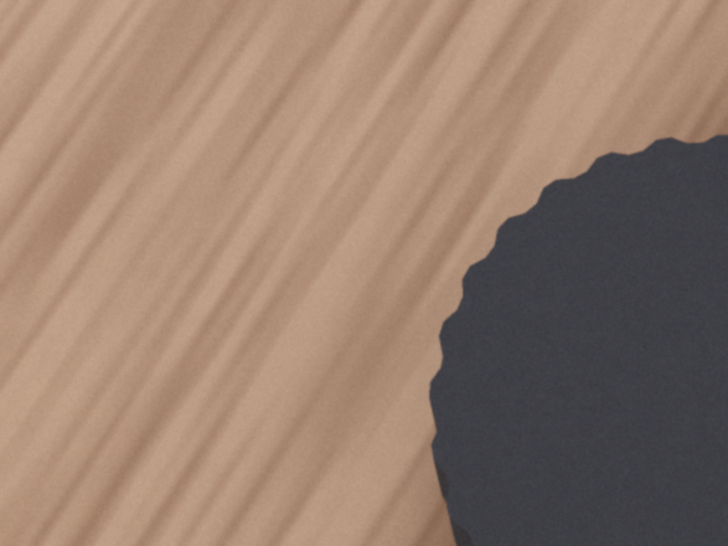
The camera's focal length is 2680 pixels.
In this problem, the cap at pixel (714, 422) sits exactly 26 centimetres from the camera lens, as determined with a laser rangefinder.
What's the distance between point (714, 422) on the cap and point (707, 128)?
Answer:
4 centimetres
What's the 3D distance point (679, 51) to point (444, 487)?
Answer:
5.6 centimetres
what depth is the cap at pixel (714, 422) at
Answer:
26 centimetres
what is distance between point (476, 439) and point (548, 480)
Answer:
0.8 centimetres
